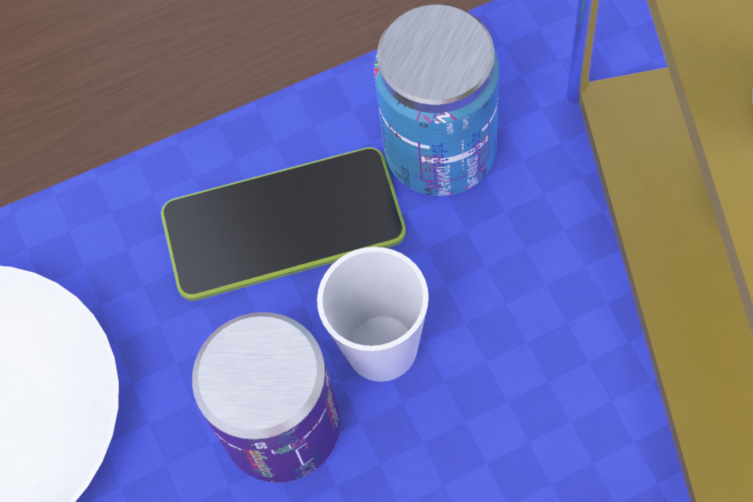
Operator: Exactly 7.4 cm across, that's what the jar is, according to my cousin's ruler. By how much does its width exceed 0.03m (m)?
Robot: 0.044m.
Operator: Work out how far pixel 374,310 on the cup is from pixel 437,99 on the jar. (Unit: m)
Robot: Approximately 0.155m.
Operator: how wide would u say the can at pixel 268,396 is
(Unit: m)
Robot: Approximately 0.071m.
